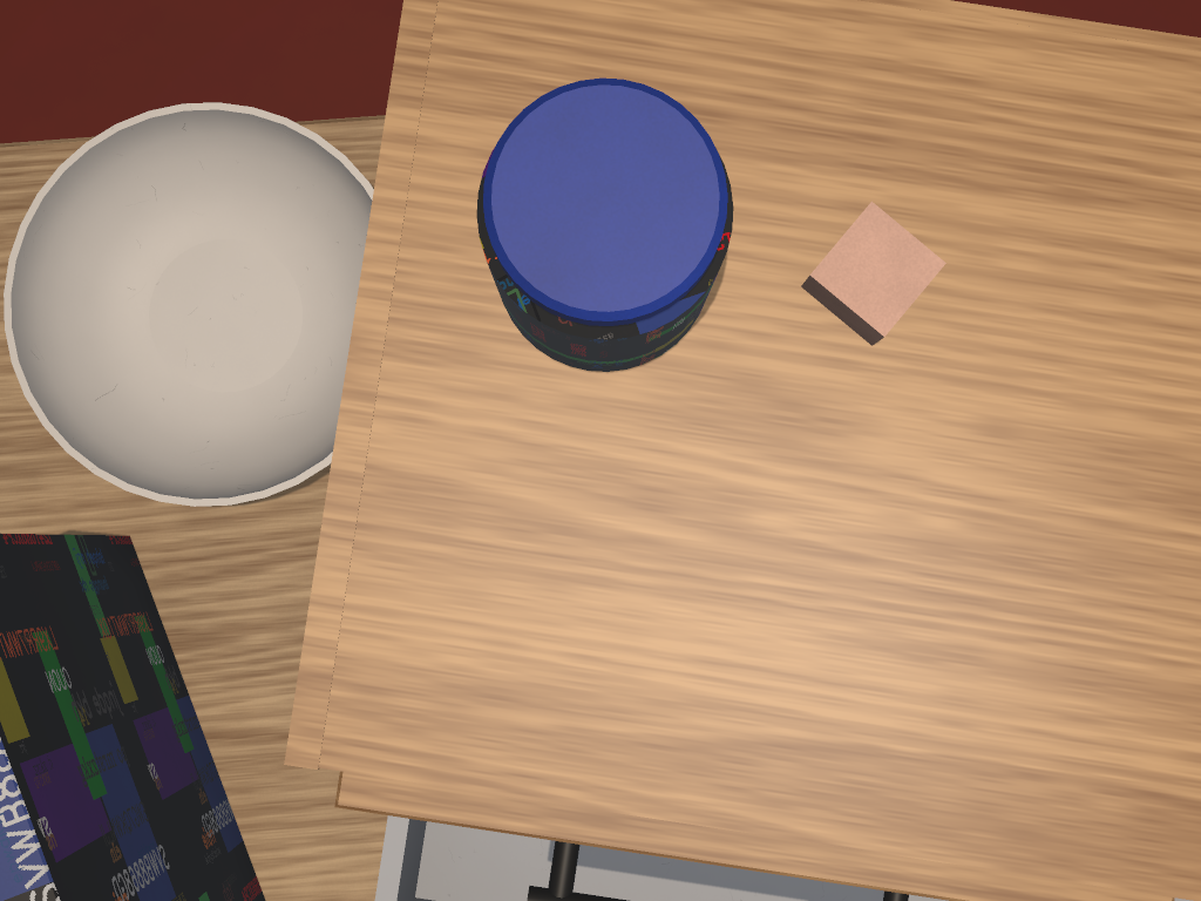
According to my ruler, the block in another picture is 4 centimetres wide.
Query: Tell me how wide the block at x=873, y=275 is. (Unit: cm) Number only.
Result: 2.6
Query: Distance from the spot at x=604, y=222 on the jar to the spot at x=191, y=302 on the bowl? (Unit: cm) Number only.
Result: 46.5
